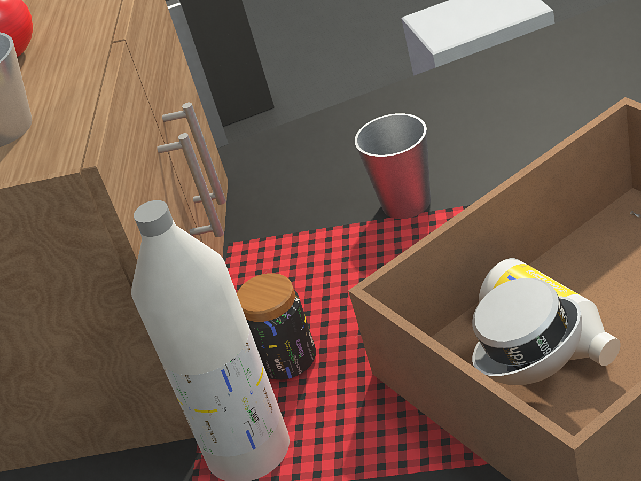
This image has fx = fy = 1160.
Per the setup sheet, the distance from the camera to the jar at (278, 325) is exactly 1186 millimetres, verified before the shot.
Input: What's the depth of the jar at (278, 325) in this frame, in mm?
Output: 1186
